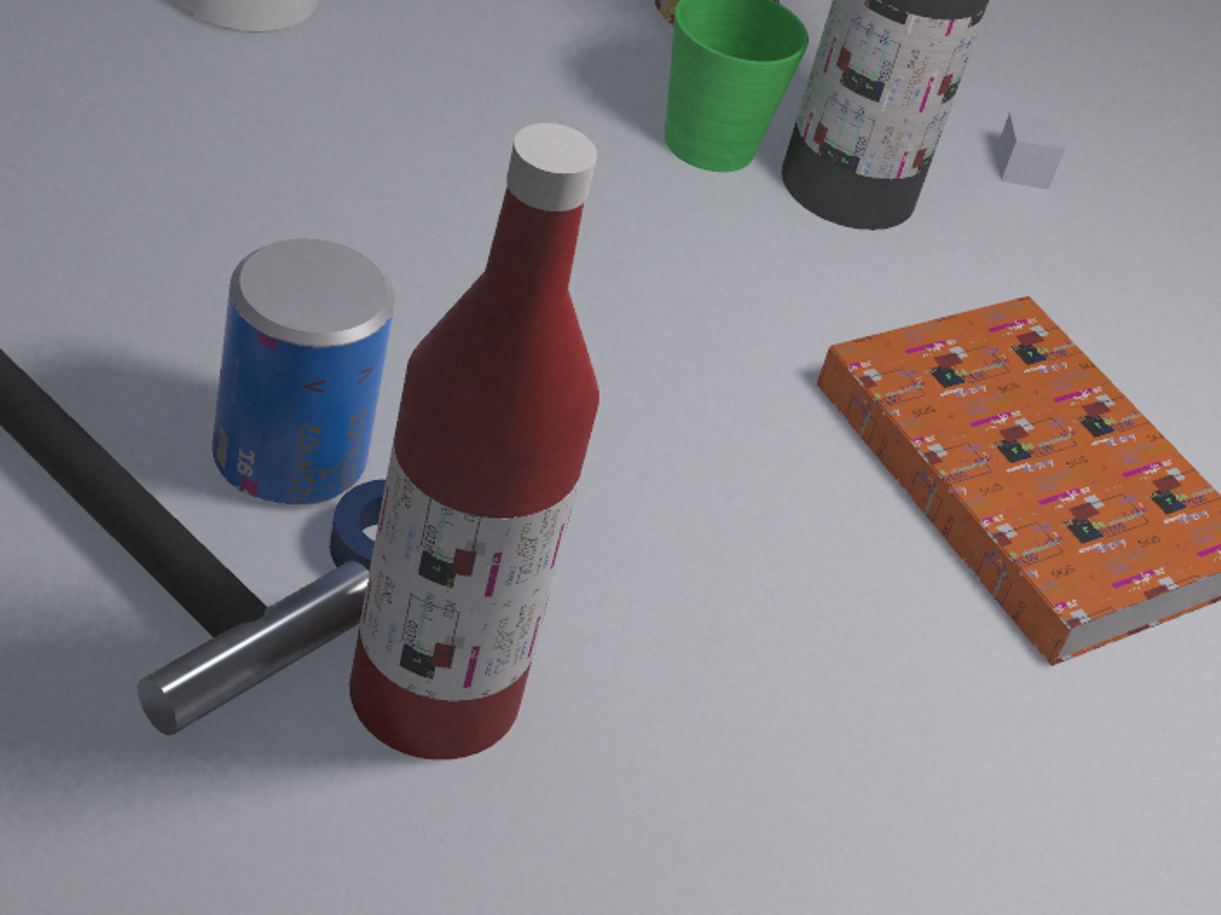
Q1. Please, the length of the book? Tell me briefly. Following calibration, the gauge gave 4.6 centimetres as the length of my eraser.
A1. Estimated 21.5 centimetres.

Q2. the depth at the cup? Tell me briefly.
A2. Estimated at 123 centimetres.

